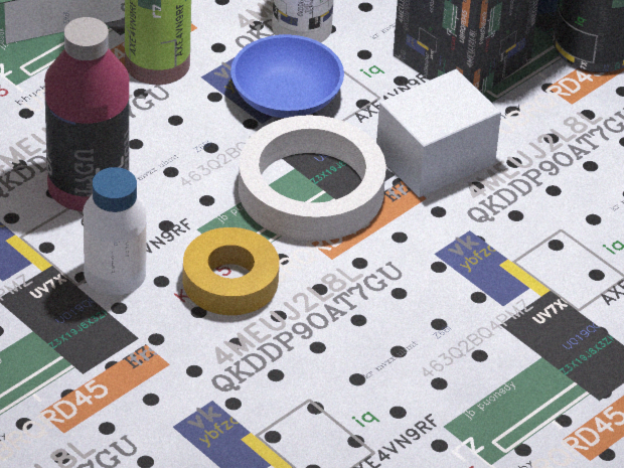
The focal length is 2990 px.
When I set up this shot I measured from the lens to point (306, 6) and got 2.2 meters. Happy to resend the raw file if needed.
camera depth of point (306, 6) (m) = 2.2
